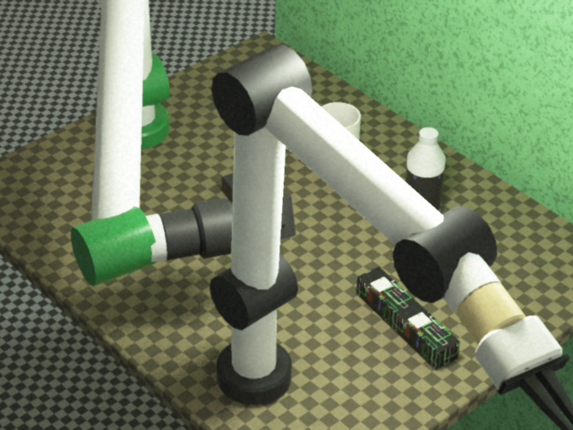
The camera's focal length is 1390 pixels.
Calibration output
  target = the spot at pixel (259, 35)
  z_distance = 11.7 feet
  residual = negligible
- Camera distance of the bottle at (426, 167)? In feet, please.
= 9.6
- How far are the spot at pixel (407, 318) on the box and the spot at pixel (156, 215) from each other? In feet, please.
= 1.8
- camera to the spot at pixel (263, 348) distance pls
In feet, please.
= 8.4
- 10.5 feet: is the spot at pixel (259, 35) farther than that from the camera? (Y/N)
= Y.
